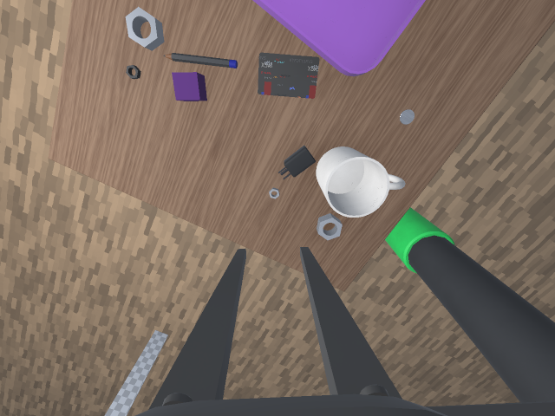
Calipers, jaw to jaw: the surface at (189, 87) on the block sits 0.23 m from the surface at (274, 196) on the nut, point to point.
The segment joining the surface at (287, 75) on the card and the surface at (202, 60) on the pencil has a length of 0.14 m.
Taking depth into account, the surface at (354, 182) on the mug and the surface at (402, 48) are 0.22 m apart.
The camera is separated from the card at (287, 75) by 0.4 m.
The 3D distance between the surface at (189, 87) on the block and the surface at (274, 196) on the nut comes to 0.23 m.
